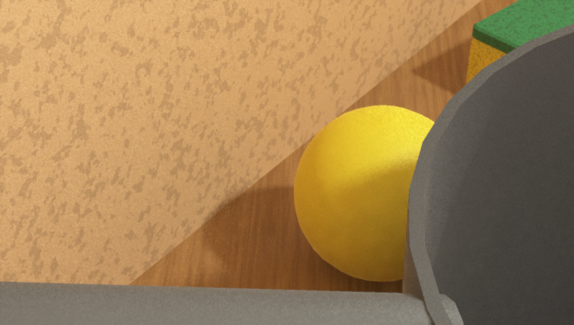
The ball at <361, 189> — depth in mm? It's 345 millimeters away.
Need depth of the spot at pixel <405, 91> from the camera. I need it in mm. It's 474 millimeters away.
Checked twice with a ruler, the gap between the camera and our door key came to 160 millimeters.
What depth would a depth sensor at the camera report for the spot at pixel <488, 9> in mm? That's 532 millimeters.
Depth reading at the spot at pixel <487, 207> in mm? Looks like 295 millimeters.
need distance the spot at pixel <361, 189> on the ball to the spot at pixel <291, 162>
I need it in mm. 91 millimeters
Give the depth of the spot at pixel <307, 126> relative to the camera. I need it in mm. It's roughly 441 millimeters from the lens.
